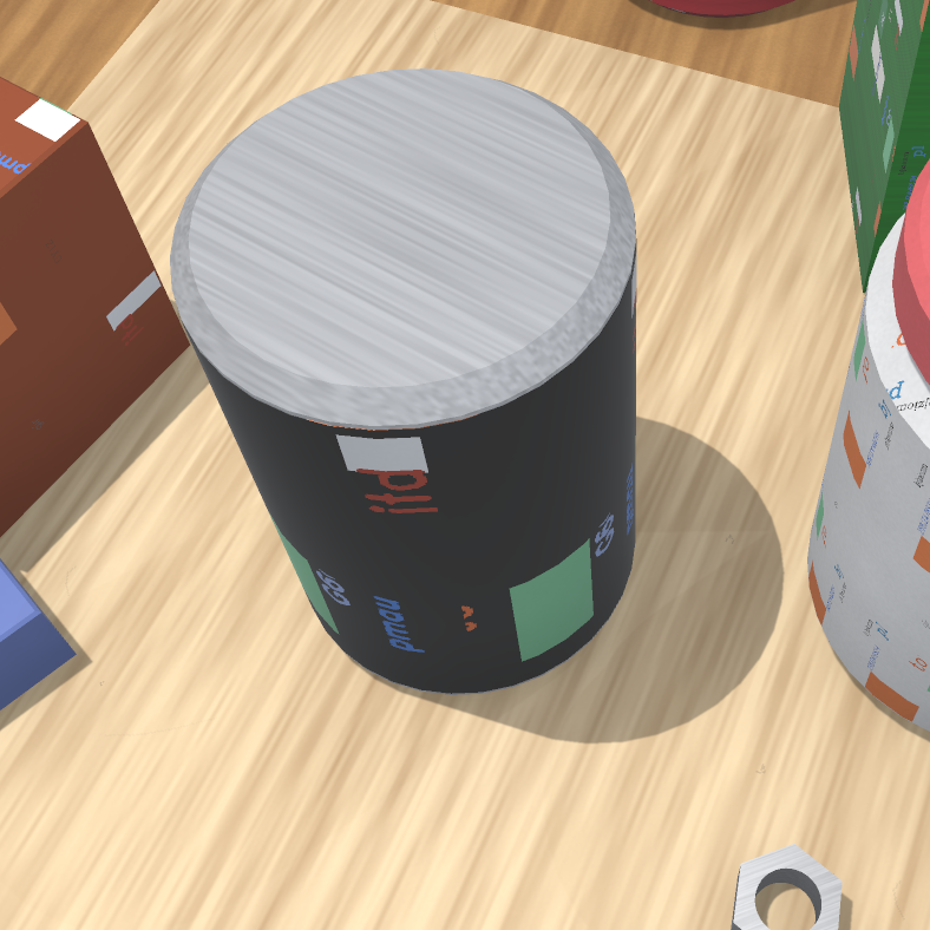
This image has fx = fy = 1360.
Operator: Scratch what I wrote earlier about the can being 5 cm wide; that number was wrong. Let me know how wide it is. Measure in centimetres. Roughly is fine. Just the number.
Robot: 7
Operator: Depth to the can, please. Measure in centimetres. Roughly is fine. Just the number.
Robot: 20
